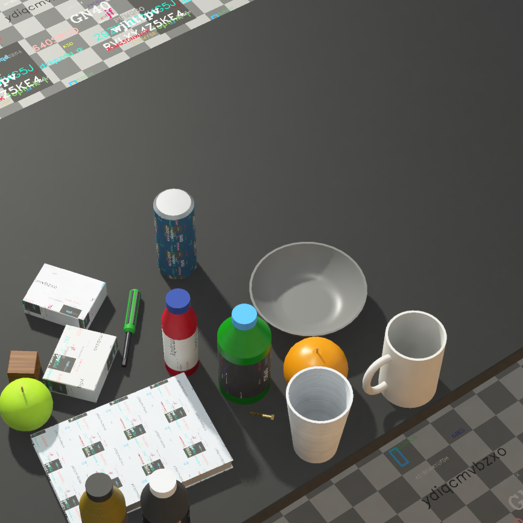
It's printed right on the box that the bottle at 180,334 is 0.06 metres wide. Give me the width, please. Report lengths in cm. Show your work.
Physical span ~ 6.0 cm (given)
So the width is 6.0 cm.
